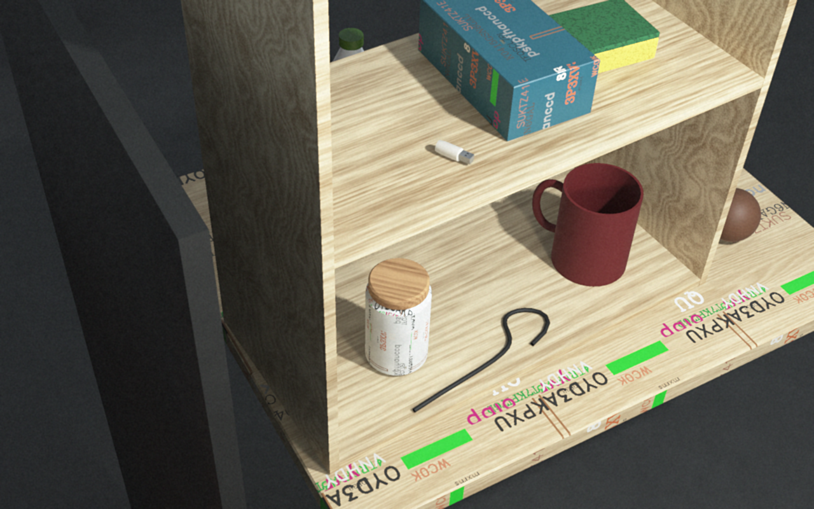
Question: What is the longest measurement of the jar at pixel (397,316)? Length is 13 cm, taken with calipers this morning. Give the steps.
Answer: Real size = 13.0 cm, as given
There's nothing to calculate: the length is 13.0 cm.
